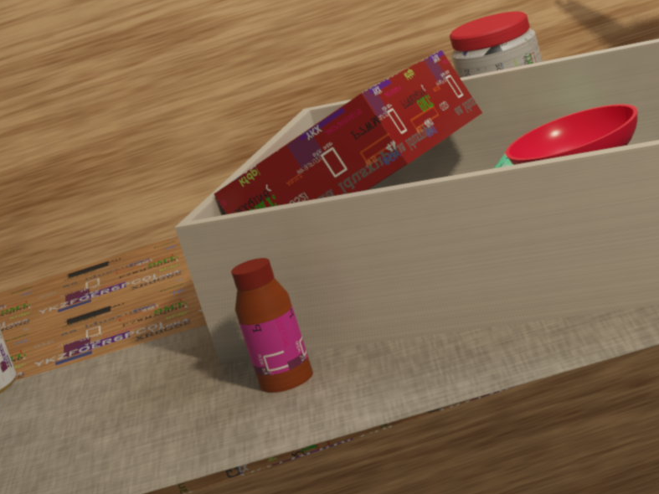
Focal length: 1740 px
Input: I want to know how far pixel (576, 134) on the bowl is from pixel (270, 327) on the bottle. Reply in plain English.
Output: Around 30cm.
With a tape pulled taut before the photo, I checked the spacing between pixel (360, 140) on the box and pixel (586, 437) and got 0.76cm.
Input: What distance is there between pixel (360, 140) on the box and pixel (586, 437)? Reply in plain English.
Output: That 0.76cm doesn't fit this picture. I'd estimate 80cm.
